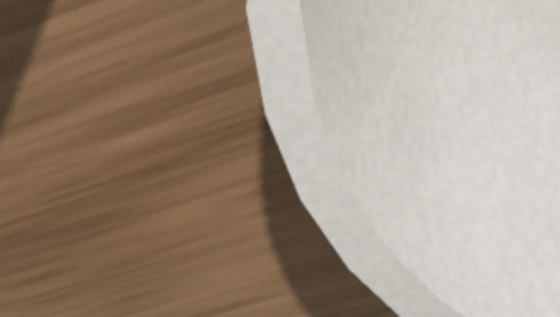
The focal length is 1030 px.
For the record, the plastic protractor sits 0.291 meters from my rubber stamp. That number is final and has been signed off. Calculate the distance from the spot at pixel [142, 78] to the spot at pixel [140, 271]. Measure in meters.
About 0.022 meters
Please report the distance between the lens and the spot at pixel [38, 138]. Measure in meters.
About 0.09 meters
